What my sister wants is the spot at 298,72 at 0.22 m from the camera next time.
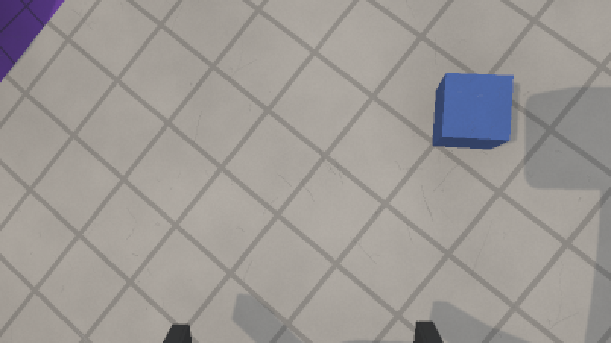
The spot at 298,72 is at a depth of 0.18 m.
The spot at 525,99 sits 0.17 m from the camera.
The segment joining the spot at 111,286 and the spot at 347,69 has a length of 0.14 m.
